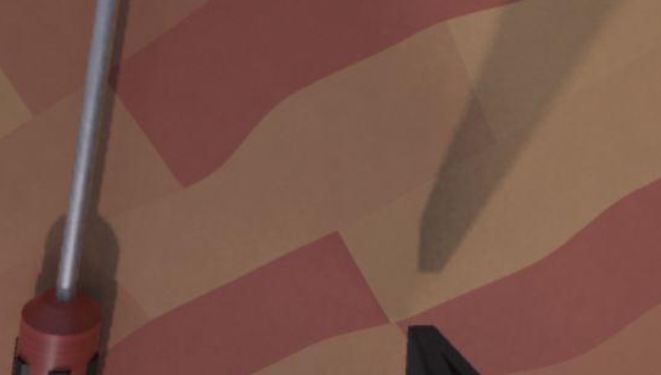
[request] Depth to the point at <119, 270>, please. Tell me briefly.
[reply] In camera coordinates, the point at <119, 270> has a depth of 0.115 meters.
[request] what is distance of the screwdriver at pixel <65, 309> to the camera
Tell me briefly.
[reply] The range from the camera to the screwdriver at pixel <65, 309> is 0.105 meters.
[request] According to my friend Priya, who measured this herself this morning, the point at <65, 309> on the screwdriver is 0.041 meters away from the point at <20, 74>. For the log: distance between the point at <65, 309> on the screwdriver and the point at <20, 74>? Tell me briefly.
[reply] From the point at <65, 309> on the screwdriver to the point at <20, 74> it is 0.041 meters.
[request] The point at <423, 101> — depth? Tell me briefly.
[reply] The point at <423, 101> is at a depth of 0.109 meters.
